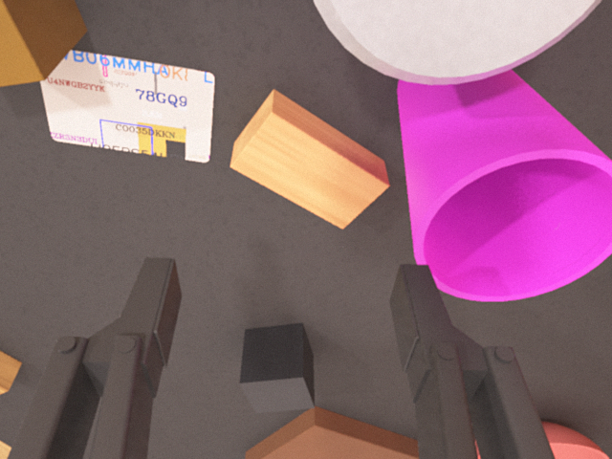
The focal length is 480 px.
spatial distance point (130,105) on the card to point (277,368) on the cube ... 0.209 m
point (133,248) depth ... 0.317 m
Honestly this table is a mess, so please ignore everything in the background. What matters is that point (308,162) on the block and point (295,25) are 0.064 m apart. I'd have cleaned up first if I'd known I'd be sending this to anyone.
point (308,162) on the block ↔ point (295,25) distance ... 0.064 m
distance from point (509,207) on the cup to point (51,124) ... 0.232 m
